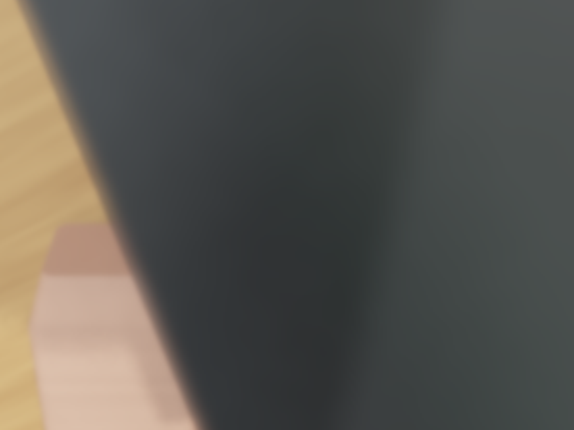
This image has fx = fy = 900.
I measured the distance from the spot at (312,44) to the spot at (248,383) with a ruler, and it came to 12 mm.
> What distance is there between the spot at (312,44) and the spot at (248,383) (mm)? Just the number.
12
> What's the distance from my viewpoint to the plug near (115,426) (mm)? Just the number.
68
